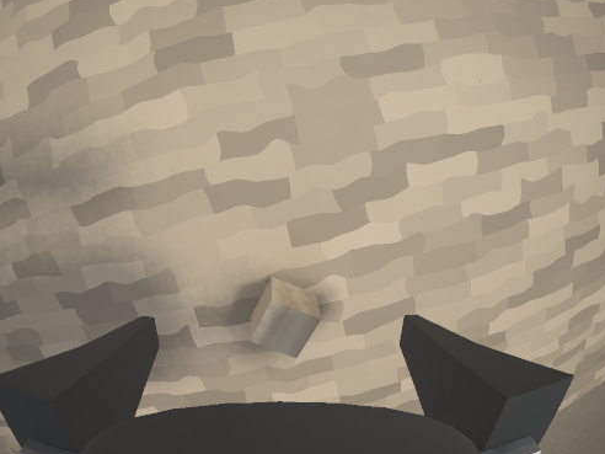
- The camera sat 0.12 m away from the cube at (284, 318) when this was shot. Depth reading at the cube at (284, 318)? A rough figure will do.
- 0.12 m.
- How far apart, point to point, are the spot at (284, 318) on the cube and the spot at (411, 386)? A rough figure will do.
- I get 0.09 m.
